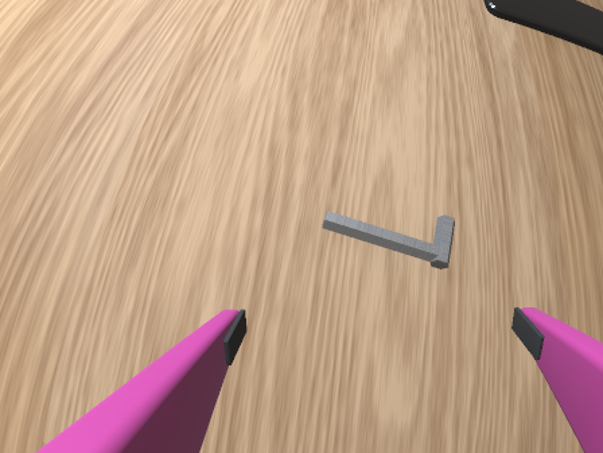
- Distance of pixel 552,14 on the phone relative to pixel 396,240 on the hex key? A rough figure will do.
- About 27 cm
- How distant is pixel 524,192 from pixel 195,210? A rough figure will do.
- About 17 cm
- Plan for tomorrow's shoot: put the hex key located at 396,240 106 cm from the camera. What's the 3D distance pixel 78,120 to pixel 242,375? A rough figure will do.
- About 16 cm
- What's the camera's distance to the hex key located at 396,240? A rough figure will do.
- About 18 cm
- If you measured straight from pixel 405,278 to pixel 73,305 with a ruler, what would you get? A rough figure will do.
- About 14 cm
